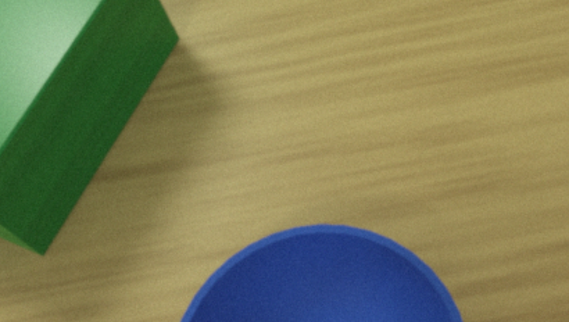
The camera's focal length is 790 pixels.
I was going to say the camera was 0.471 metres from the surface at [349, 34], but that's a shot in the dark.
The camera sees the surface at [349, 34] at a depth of 0.34 metres.
